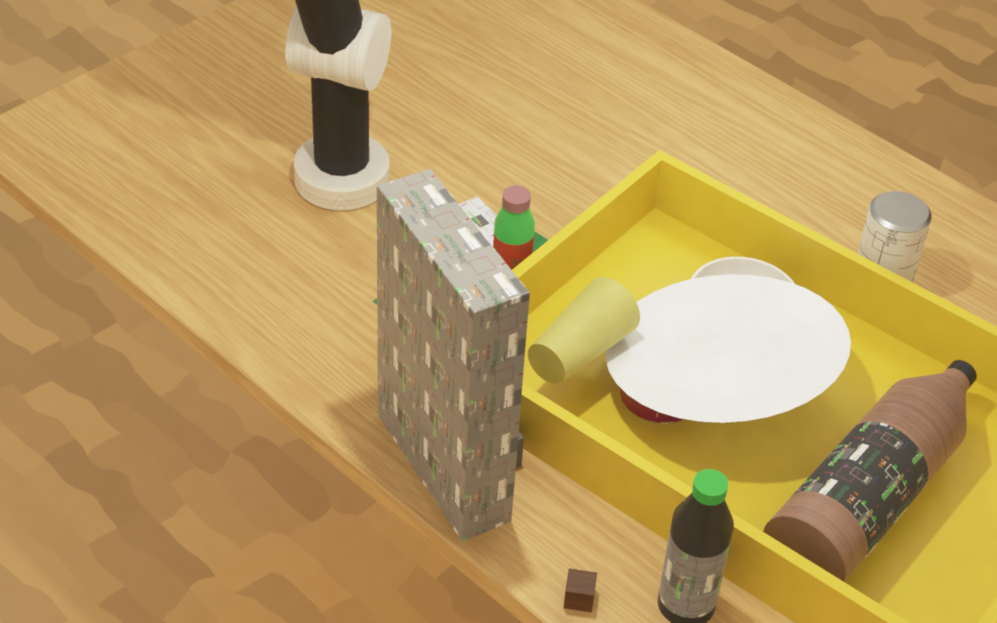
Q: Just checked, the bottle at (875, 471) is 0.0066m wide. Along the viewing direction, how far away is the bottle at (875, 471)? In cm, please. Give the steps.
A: 0.0066m can't be right, so I'll go by the picture.
Physical size ≈ 8.6 cm
Endpoints: (849, 433), (919, 492)
Size in pixels = √((919 − 849)² + (492 − 433)²) = 92 px
Focal length ≈ 1720 px
Depth = focal length × physical size / size in pixels = 1720 × 8.6 / 92 = 160.8 cm
